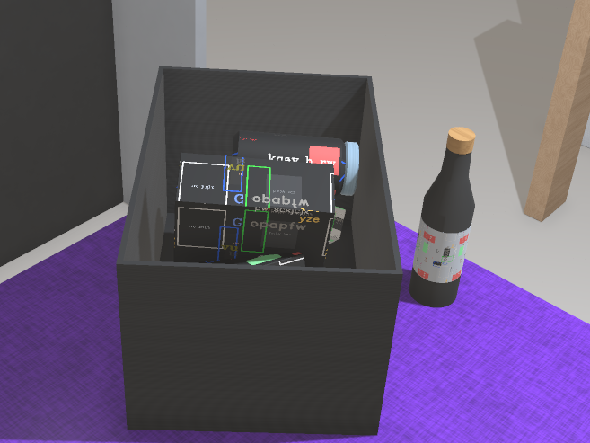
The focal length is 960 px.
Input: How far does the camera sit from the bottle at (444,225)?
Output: about 1.107 metres
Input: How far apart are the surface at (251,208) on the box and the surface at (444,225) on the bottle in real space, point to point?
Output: about 0.259 metres
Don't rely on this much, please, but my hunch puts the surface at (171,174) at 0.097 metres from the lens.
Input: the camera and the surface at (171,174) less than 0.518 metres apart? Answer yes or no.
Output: no
